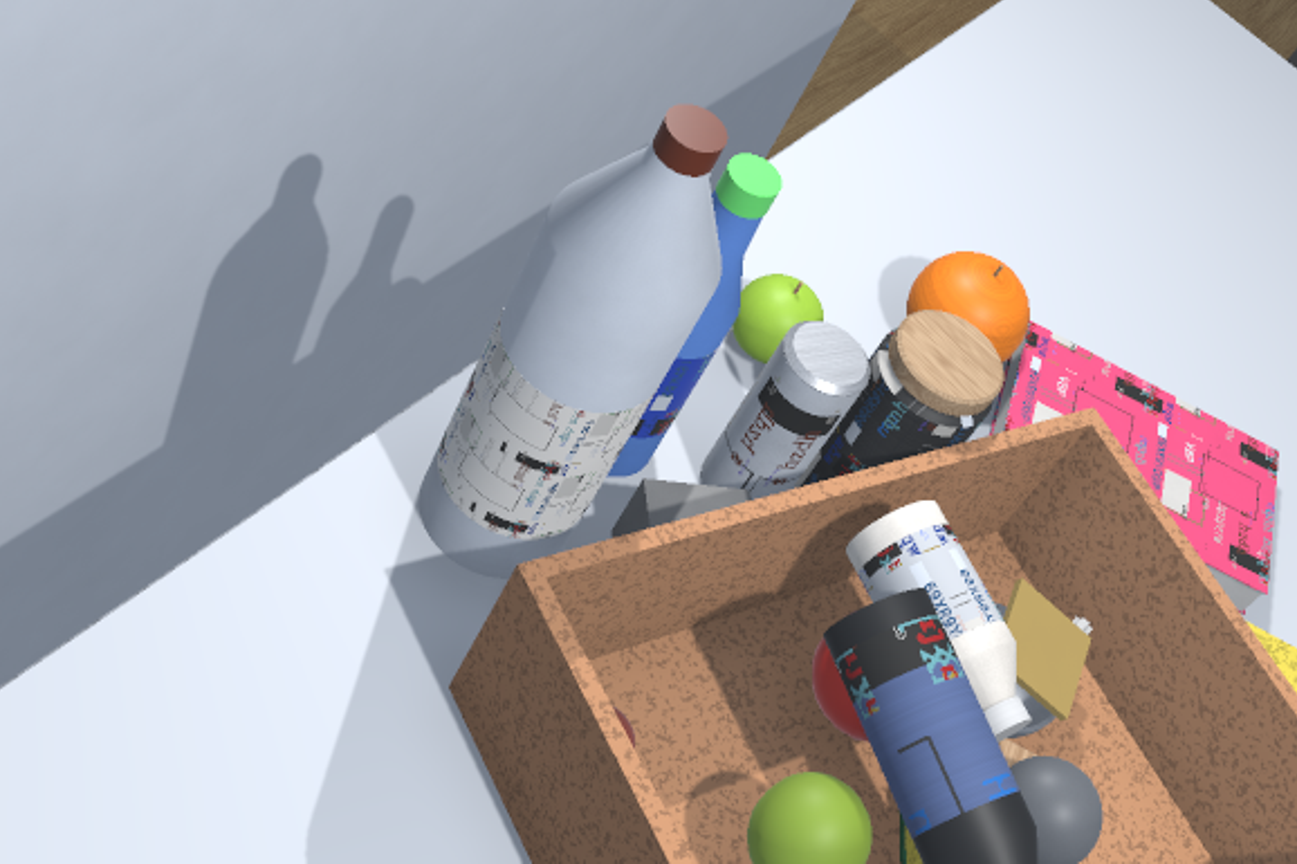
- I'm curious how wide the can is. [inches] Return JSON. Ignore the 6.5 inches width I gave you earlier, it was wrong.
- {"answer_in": 1.9}
